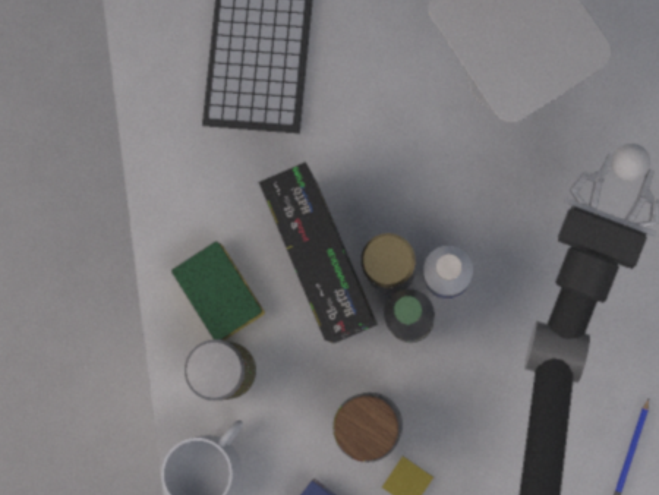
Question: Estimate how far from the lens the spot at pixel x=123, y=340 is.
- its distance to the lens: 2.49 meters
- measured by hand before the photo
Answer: Depth: 2.49 meters.

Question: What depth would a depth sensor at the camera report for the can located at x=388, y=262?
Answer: The camera is 1.45 meters from the can located at x=388, y=262.

